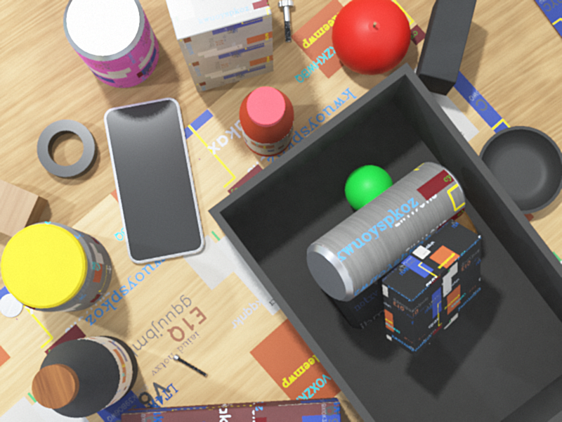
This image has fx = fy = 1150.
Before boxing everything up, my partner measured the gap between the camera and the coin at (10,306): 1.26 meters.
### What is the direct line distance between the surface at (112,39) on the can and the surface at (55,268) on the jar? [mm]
Approximately 232 mm

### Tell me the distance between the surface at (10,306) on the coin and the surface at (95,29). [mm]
Approximately 329 mm

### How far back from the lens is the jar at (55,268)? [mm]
Approximately 1103 mm

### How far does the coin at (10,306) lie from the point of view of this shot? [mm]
1260 mm

